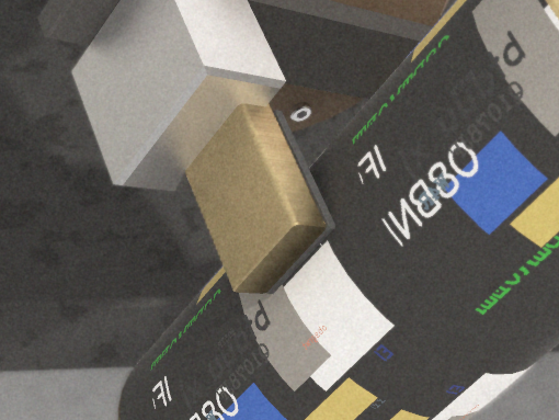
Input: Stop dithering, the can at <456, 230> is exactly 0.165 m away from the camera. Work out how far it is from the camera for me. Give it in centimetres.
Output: 16.5 centimeters.
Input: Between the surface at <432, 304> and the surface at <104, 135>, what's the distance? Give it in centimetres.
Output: 5.5 centimeters.
